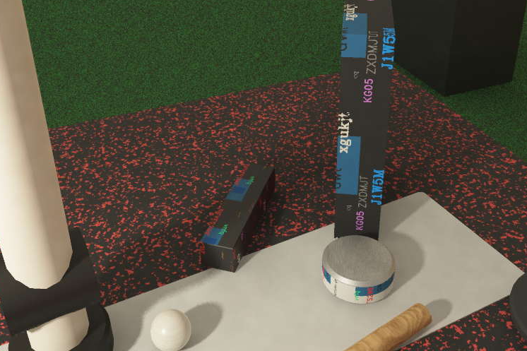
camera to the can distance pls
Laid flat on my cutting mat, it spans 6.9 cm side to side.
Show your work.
Actual size = 6.9 cm (given)
Edge pixels: (322, 268), (394, 271)
Size in pixels = sqrt((394 - 322)^2 + (271 - 268)^2) = 72 px
Focal length ≈ 600 px
Depth = focal length * actual size / size in pixels = 600 * 6.9 / 72 = 57.5 cm
